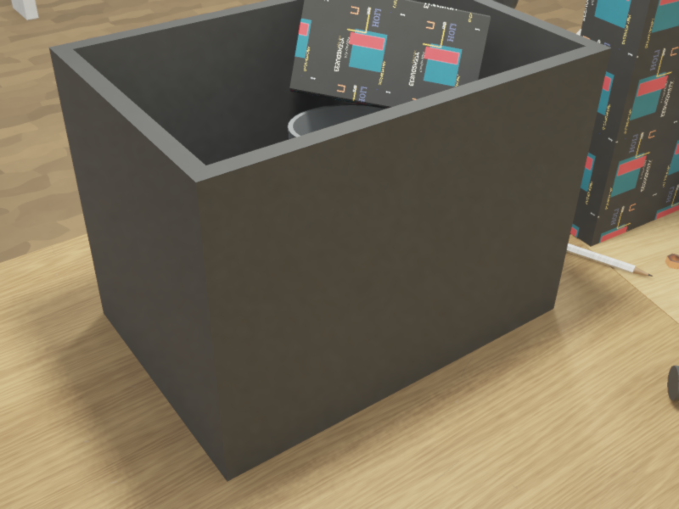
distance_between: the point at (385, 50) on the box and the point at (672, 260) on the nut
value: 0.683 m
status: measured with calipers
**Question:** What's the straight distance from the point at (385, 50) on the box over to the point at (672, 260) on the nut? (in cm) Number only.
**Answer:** 68.3

